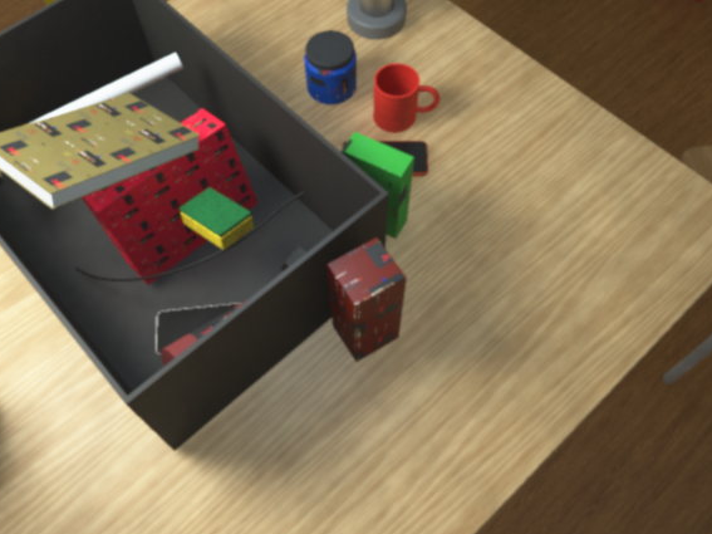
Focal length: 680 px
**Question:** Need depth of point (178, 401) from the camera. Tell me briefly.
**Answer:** Depth: 83.2 centimeters.

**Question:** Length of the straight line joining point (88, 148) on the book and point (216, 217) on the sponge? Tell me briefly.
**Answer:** About 18.7 centimeters apart.

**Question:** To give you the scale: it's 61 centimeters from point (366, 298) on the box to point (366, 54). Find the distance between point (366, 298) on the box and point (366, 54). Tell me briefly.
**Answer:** Straight line: 61 centimeters.

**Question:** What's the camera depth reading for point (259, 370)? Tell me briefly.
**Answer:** Depth: 93.2 centimeters.

